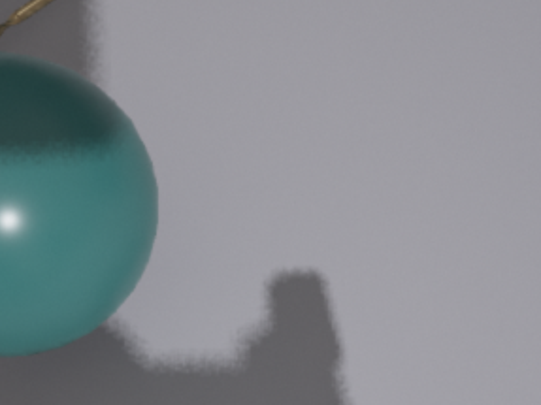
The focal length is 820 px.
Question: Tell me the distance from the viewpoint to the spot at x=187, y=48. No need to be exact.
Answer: 24 cm

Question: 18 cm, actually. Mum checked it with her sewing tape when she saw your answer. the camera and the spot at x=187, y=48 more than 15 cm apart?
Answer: Yep

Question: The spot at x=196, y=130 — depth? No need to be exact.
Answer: 17 cm

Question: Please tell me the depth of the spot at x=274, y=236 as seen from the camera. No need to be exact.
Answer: 16 cm

